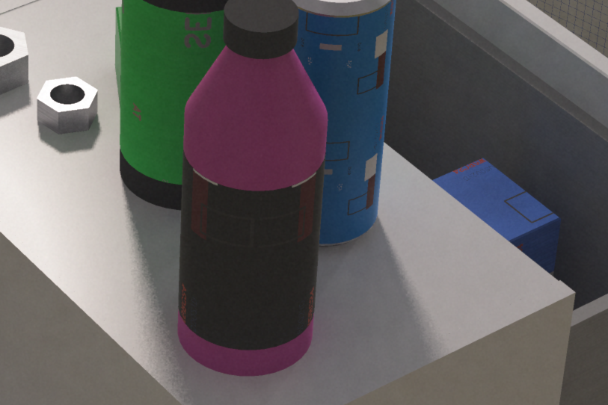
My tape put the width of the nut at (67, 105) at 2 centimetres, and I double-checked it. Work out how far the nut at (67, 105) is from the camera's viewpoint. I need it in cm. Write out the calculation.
Actual size = 2.0 cm (from the question)
Edges: (37, 105), (96, 105)
Size in the image = 96 − 37 = 59 px
Focal length ≈ 2820 px
Distance from the camera = focal length × actual size ÷ size in the image = 2820 × 2.0 ÷ 59 = 95.6 cm
